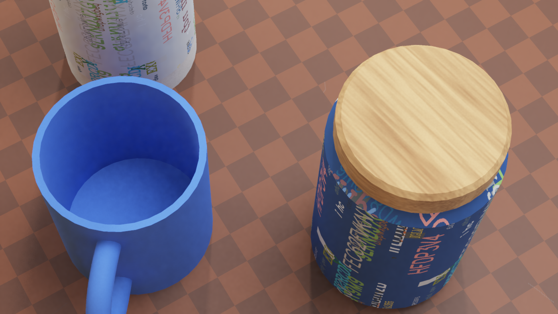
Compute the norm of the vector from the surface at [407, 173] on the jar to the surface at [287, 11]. Roughly 197 mm.
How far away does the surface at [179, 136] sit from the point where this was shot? Roughly 456 mm.
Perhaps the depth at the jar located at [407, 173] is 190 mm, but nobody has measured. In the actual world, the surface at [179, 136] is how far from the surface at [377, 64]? Roughly 112 mm.
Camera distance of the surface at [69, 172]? Roughly 464 mm.
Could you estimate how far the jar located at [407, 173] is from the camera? Roughly 363 mm.
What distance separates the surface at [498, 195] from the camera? Roughly 495 mm.
